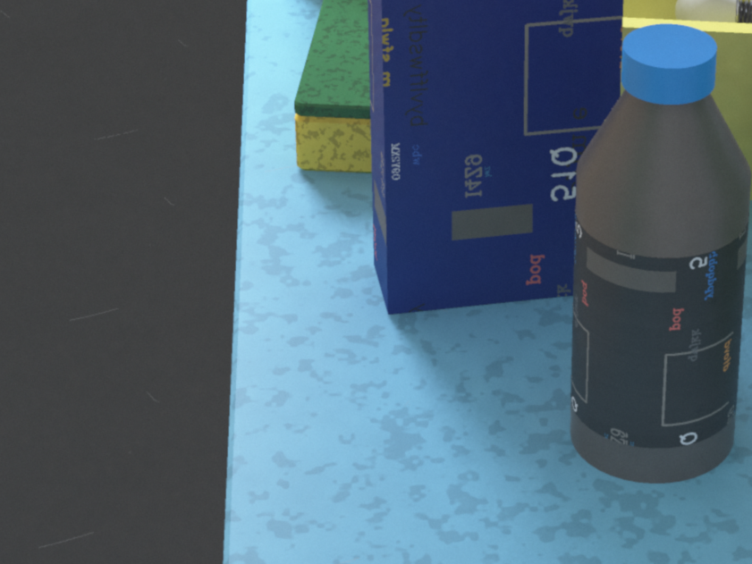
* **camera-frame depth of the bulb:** 1150 mm
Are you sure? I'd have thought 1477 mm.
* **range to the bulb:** 1150 mm
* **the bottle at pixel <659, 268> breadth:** 56 mm
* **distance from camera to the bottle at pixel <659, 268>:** 850 mm
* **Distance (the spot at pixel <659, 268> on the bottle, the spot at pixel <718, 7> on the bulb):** 321 mm
